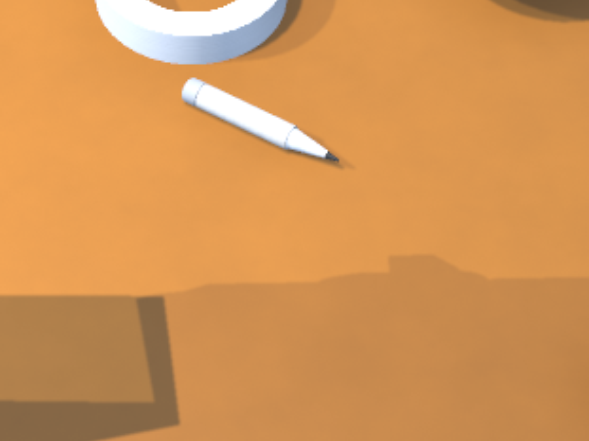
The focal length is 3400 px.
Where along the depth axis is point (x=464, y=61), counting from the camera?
roughly 1.98 m
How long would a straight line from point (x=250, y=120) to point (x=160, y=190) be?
roughly 0.07 m
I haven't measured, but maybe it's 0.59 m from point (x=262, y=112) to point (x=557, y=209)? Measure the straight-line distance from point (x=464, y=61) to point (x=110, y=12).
roughly 0.21 m
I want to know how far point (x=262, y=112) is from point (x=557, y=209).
roughly 0.18 m
